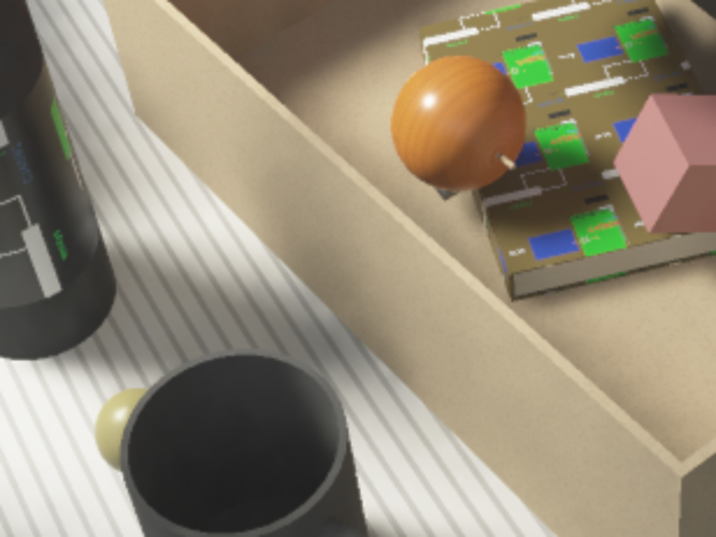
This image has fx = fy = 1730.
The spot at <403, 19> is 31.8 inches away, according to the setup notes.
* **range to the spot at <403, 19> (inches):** 31.8
